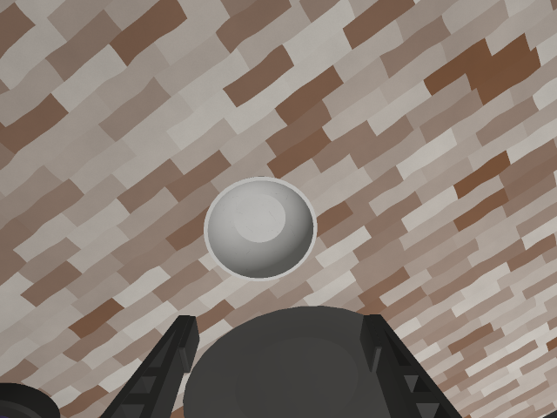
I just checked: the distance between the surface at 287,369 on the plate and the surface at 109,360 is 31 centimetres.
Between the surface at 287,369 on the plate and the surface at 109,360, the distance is 31 centimetres.
